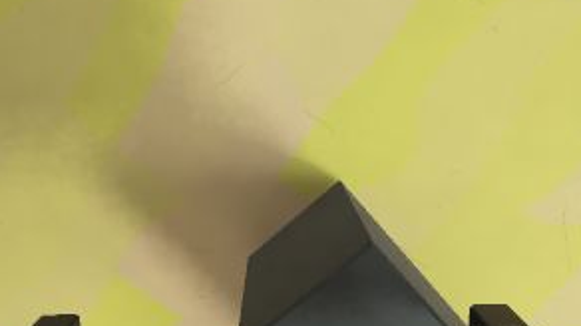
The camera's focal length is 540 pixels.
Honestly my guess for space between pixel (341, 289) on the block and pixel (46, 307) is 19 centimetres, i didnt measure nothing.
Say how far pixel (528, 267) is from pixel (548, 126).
roughly 5.8 centimetres
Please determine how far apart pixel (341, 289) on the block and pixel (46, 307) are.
Around 14.4 centimetres.
